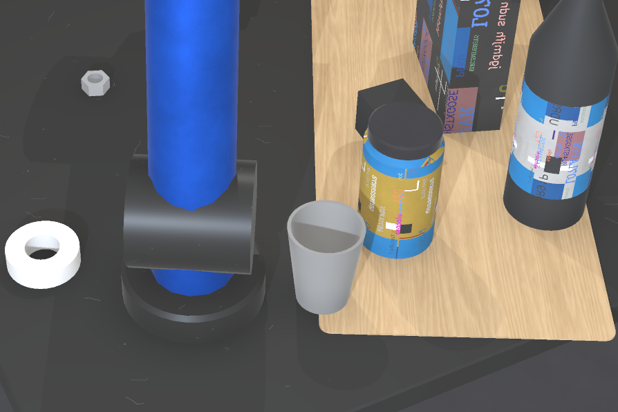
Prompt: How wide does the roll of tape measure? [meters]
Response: 0.07 meters.

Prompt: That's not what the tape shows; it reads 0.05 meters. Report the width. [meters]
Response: 0.05 meters.

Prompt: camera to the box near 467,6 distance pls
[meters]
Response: 1 meter.

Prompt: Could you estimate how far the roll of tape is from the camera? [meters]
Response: 0.96 meters.

